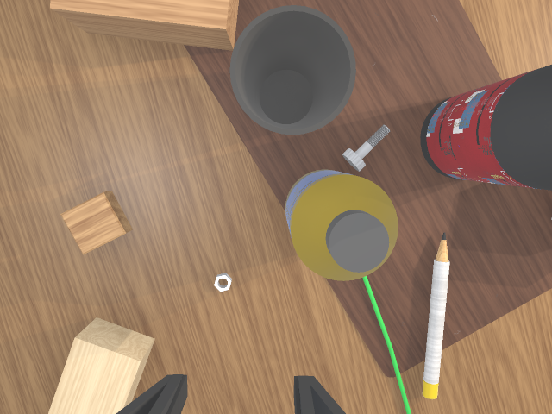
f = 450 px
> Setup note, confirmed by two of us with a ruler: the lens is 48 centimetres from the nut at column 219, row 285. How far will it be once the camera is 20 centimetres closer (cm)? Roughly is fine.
28
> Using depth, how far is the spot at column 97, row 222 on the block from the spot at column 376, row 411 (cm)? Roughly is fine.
37
